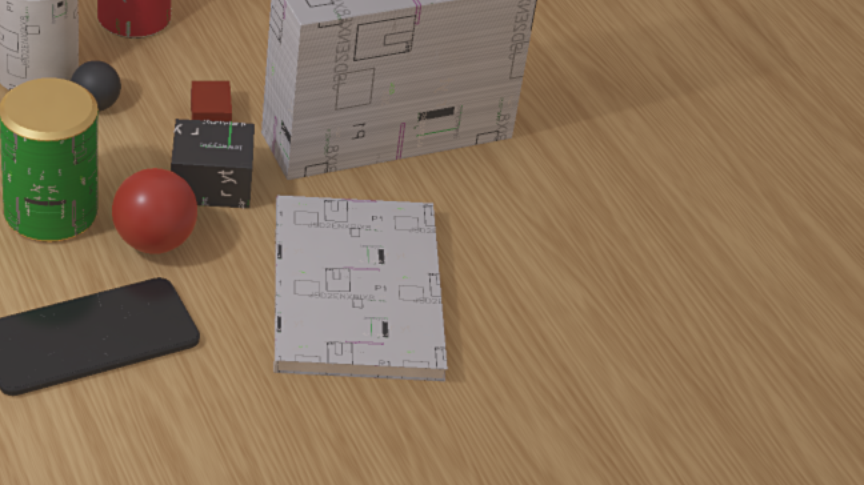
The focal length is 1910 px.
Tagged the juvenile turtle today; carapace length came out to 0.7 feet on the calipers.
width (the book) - 0.4 feet
